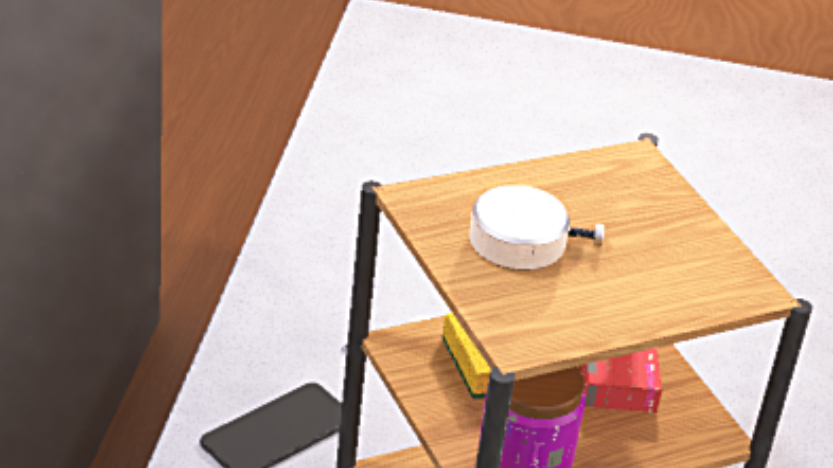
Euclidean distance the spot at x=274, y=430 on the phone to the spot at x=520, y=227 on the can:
1.5 feet
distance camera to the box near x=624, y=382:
5.4 feet
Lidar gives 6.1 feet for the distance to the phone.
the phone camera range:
6.1 feet
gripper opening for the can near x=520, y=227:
0.3 feet
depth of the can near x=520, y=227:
5 feet
